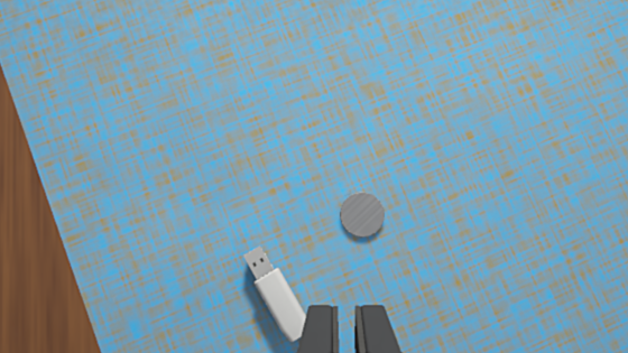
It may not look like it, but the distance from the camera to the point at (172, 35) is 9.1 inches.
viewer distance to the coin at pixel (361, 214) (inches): 8.6
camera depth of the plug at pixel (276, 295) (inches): 8
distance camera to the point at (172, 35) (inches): 9.1
